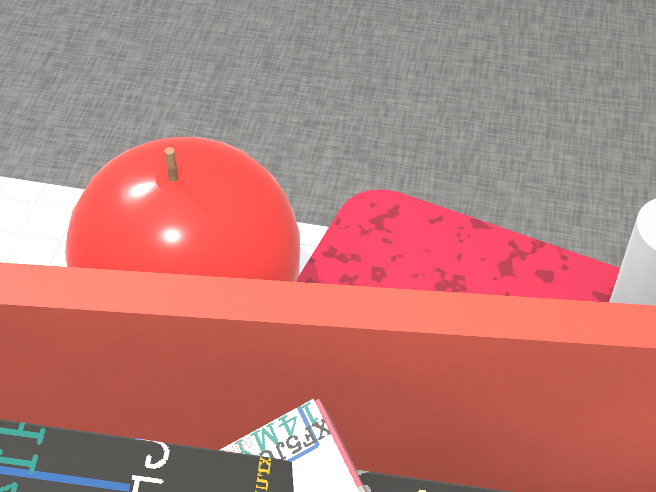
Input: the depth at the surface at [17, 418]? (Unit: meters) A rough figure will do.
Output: 0.29 m
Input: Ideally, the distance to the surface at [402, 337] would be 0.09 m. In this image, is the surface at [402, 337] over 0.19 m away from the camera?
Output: yes
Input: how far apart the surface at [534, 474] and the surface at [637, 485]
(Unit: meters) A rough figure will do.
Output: 0.03 m
